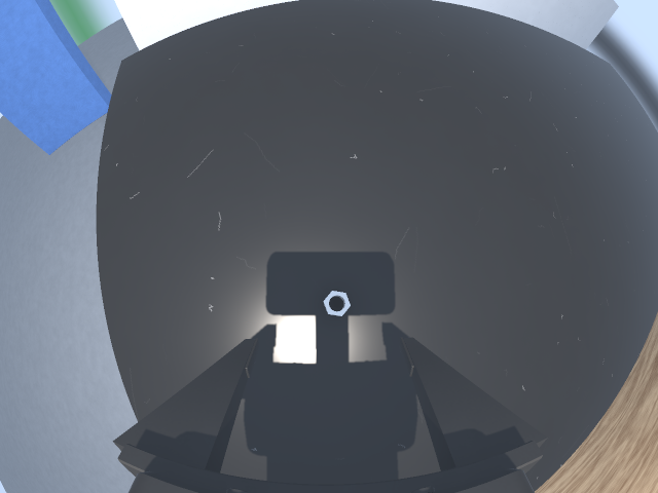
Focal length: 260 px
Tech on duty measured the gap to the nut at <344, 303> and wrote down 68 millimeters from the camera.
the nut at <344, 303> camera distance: 68 millimeters
